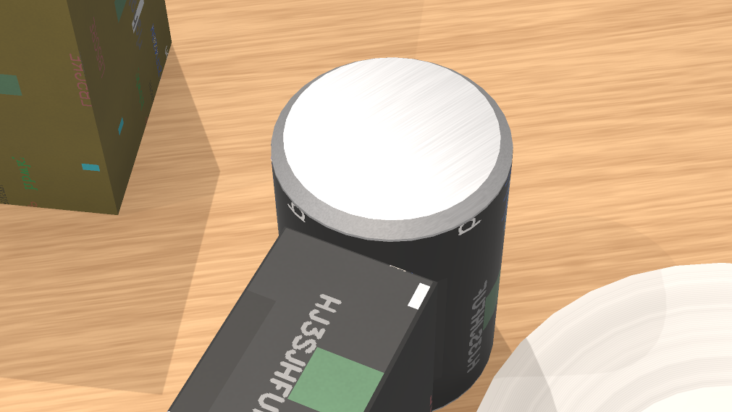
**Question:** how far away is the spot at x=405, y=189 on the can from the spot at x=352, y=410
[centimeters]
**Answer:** 14.5

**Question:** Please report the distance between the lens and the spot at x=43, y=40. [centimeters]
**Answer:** 47.7

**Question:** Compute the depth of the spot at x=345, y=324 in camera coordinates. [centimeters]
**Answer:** 28.9

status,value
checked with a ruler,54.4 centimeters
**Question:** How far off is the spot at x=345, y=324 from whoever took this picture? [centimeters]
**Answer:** 54.4

